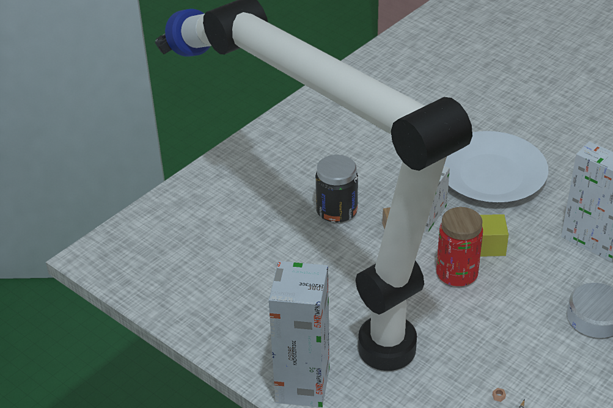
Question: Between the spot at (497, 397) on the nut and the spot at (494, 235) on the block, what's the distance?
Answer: 0.28 metres.

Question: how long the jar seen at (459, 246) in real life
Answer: 0.12 metres.

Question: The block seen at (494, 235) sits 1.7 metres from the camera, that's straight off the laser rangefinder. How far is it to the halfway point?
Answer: 0.85 metres.

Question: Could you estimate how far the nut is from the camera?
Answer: 1.51 metres.

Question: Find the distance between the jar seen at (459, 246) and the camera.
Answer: 1.62 metres.

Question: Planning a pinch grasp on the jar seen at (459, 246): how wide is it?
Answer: 0.06 metres.

